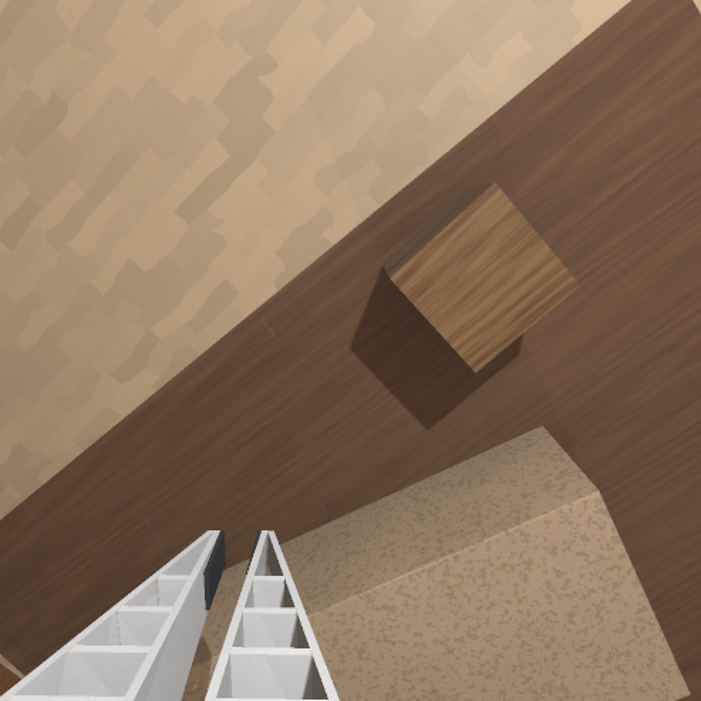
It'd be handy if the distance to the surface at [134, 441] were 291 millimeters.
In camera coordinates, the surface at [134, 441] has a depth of 315 millimeters.
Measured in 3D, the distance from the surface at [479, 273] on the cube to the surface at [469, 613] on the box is 150 millimeters.
